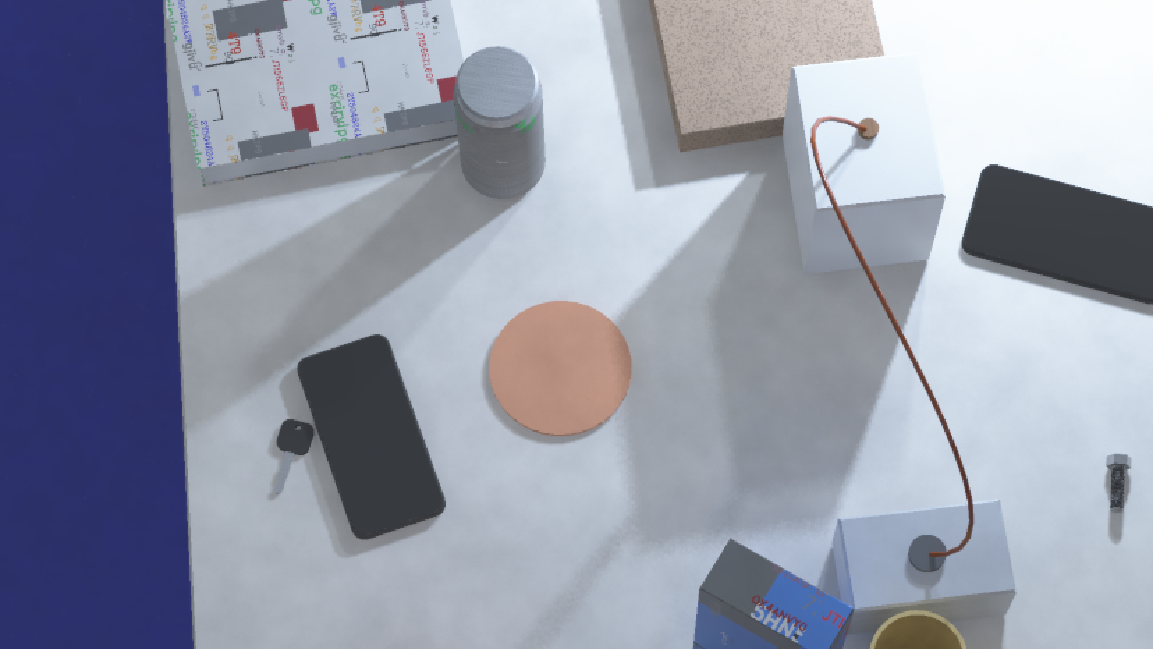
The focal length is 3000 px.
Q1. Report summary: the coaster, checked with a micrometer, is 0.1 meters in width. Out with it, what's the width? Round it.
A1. 0.1 meters

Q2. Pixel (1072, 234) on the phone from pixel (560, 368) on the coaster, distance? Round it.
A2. Approx. 0.4 meters

